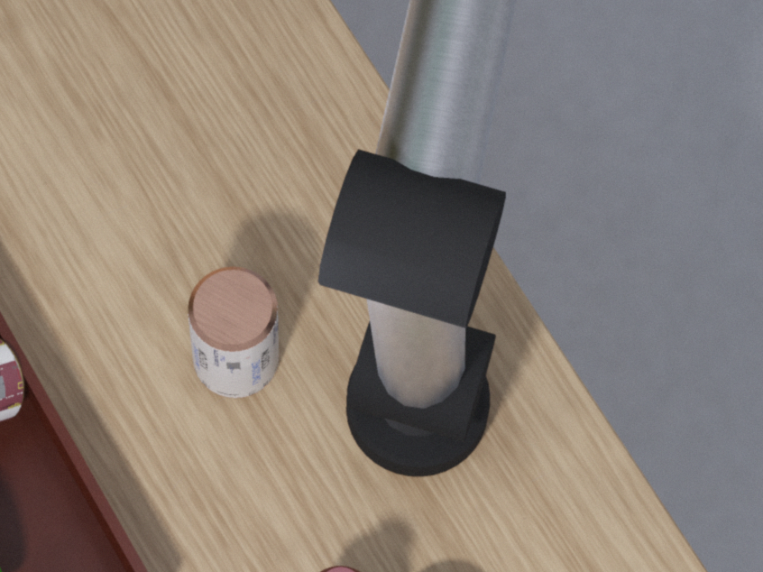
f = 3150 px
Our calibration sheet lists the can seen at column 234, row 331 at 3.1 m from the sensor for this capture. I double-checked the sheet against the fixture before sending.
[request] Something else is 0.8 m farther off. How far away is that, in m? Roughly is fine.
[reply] 3.9 m.
